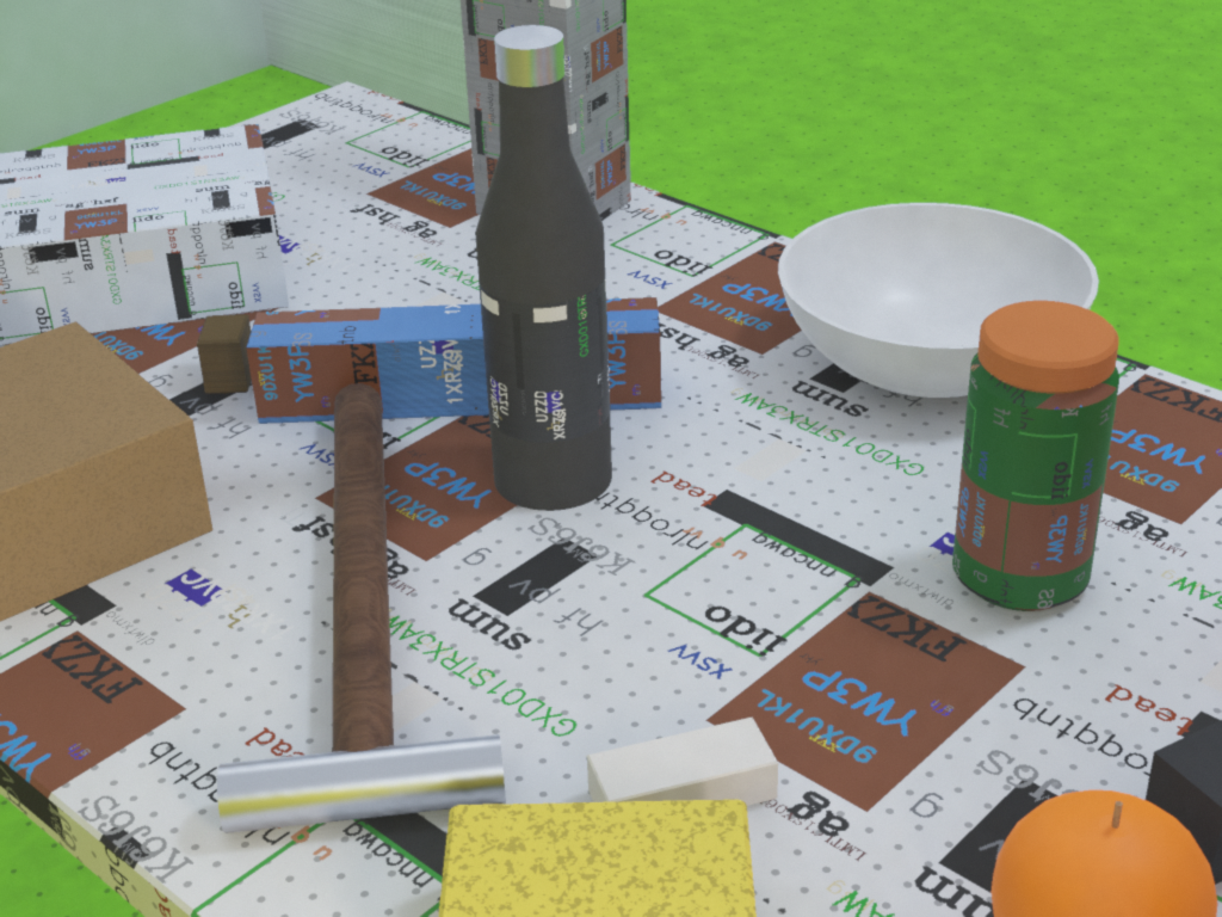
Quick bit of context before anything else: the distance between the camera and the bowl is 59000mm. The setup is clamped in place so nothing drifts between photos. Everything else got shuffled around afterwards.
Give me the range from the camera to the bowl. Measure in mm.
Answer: About 1038mm, going by the photo. Is 59000mm a typo?
